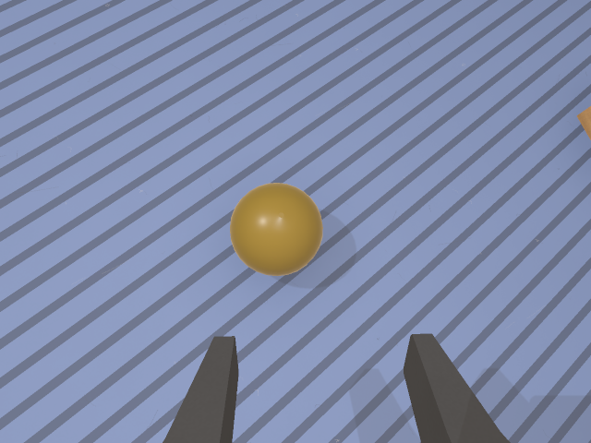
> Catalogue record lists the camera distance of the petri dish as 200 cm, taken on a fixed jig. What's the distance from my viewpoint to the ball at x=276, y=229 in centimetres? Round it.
18 cm.
